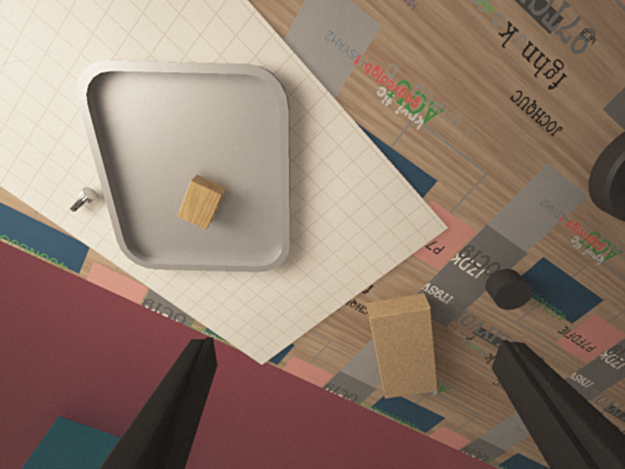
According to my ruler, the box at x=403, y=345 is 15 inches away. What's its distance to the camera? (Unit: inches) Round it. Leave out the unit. 15
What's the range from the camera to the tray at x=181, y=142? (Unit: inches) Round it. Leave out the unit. 12
